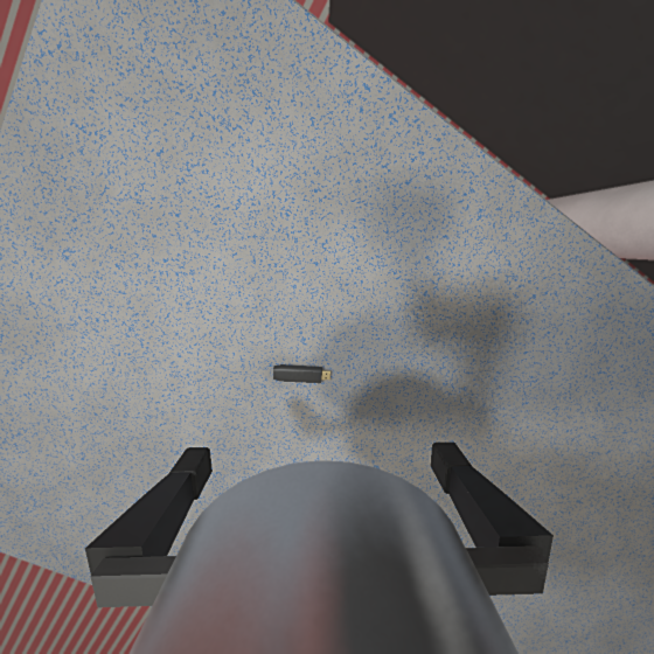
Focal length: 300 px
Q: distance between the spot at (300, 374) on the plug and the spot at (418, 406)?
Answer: approx. 107 millimeters
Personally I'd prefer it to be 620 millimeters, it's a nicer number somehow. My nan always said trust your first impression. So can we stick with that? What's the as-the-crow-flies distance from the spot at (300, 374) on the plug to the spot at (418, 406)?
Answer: approx. 107 millimeters
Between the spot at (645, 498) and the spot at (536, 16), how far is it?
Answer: approx. 608 millimeters
